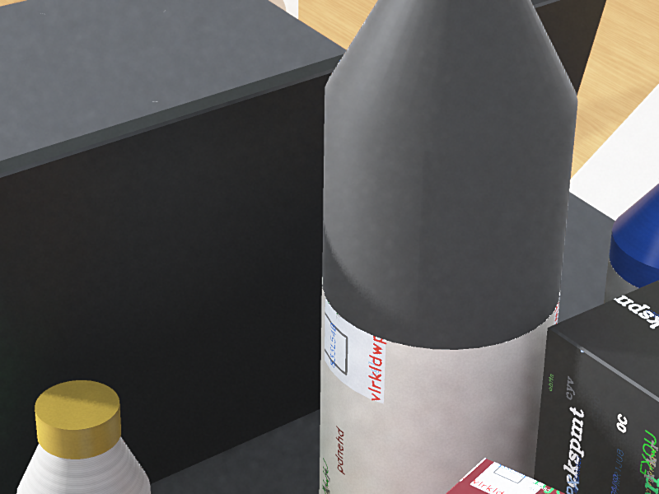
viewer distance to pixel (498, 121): 57.5 cm
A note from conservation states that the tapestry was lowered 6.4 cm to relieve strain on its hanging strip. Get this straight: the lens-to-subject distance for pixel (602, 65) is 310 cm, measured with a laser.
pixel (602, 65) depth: 310 cm
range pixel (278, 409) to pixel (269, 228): 12.5 cm
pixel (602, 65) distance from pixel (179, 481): 241.1 cm
